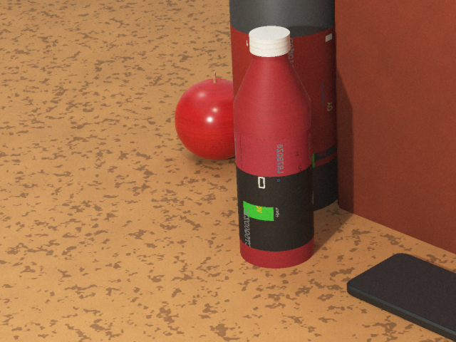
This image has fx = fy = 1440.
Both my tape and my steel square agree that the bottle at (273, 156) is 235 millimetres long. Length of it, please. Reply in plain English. It's 235 millimetres long.
